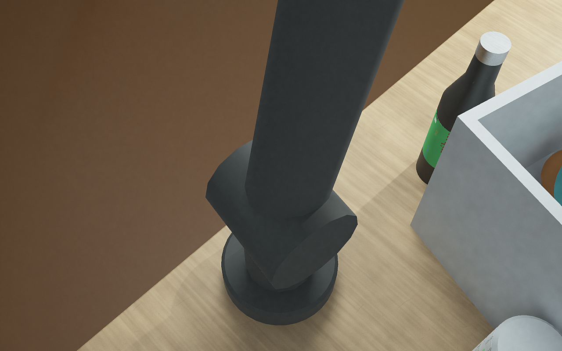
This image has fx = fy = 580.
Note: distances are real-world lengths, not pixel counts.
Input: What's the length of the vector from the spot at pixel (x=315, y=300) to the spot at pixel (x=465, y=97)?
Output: 27.1 cm.
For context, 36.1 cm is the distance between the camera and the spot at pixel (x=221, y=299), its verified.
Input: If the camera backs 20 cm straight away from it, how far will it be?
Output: 56.1 cm.
